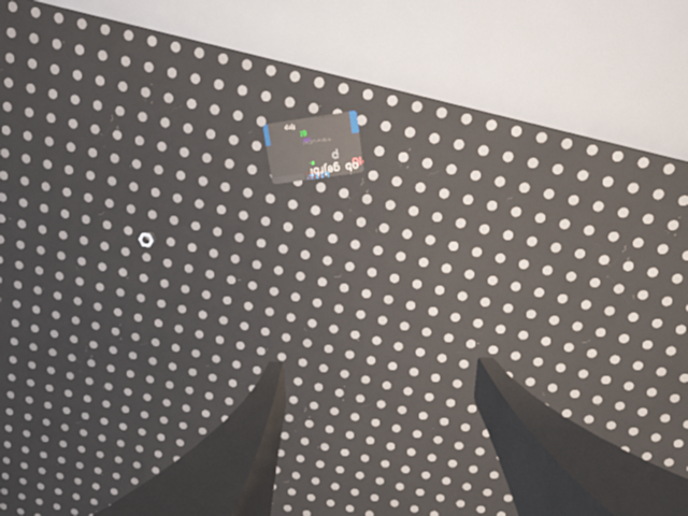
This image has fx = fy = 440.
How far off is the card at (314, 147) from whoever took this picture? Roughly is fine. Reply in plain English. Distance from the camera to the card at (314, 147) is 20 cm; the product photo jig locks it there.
The card at (314, 147) has a depth from the camera of 20 cm.
